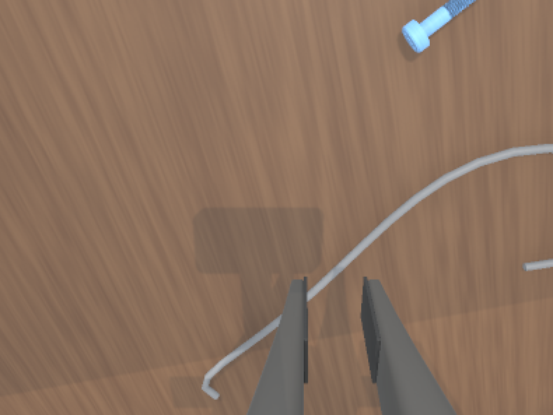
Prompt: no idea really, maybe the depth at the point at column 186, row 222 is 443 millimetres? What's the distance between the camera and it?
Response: roughly 189 millimetres

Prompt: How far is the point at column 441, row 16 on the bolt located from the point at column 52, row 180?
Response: roughly 175 millimetres

